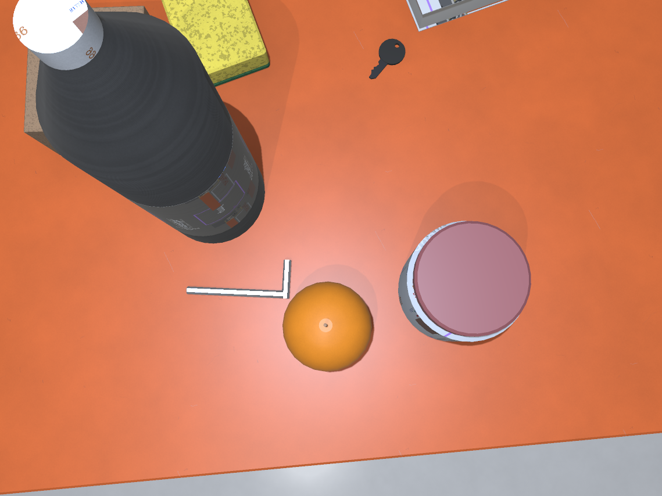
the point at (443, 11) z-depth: 56.1 centimeters
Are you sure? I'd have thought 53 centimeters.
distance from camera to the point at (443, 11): 56.1 centimeters
